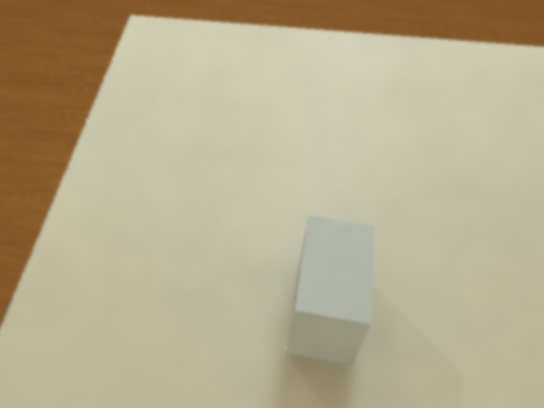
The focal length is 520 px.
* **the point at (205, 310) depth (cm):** 25
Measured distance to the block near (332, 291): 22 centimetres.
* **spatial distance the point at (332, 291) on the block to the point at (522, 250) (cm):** 14
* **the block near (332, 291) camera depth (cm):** 22
